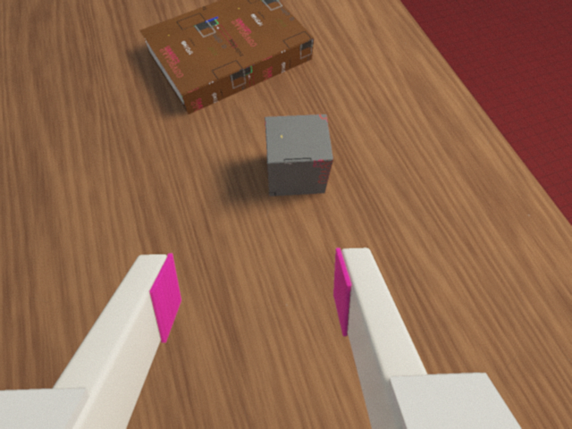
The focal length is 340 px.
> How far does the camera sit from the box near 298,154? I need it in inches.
13.4 inches
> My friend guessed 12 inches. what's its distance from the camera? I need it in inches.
13.4 inches
